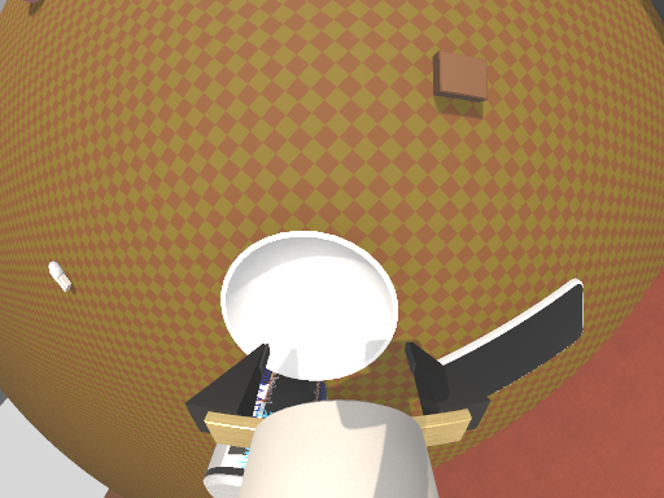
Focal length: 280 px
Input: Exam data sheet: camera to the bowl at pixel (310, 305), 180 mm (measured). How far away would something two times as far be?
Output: 360 mm
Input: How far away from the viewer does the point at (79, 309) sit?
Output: approx. 203 mm
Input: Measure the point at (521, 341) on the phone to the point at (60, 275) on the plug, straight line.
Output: approx. 423 mm
